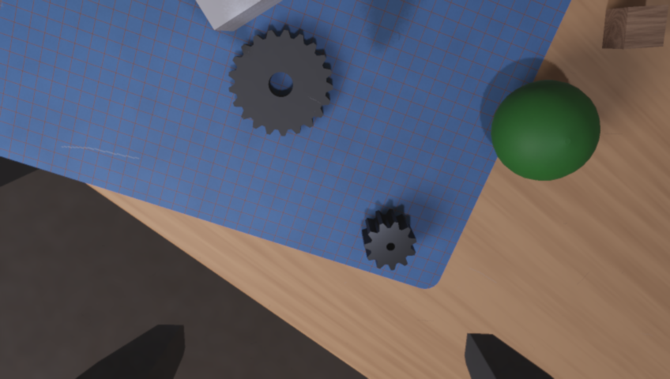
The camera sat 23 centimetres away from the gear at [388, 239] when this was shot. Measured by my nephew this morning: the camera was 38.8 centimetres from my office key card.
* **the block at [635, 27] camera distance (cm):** 20.5
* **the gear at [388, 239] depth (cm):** 23
